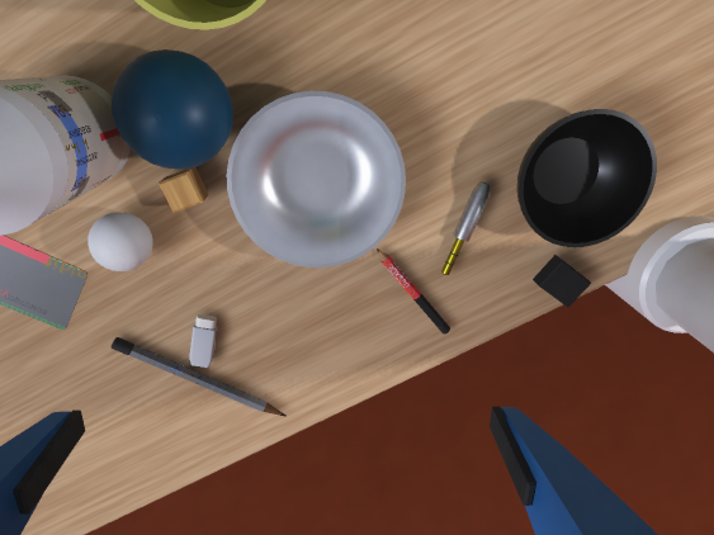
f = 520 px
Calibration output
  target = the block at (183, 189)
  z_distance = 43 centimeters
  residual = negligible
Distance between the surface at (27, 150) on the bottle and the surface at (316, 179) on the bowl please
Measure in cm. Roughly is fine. 22 centimeters
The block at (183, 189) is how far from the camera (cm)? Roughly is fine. 43 centimeters
